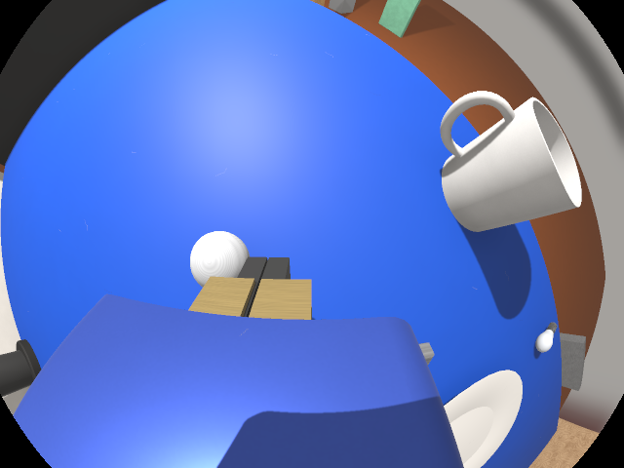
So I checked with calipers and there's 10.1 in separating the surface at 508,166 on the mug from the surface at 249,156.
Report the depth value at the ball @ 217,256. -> 5.8 in.
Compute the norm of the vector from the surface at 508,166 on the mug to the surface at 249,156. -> 10.1 in.
